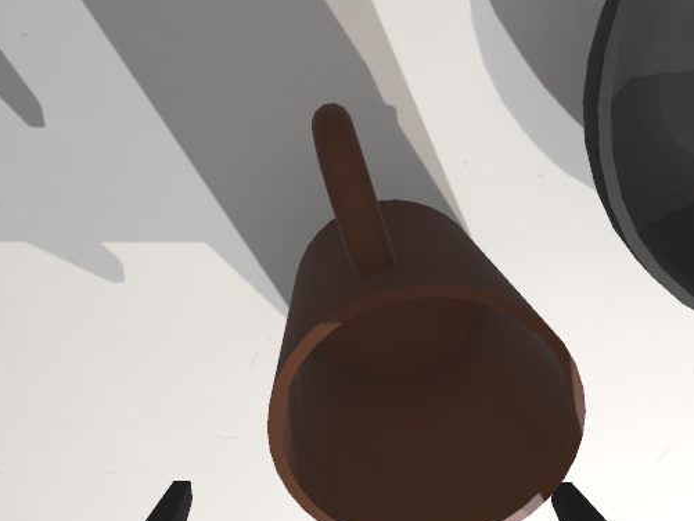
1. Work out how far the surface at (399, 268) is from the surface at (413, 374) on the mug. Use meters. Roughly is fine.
0.09
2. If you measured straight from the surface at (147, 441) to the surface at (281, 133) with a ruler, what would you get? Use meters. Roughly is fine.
0.14
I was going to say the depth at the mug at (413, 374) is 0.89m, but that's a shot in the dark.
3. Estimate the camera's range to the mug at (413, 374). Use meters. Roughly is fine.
0.2
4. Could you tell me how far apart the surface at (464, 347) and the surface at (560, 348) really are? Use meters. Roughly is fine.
0.08
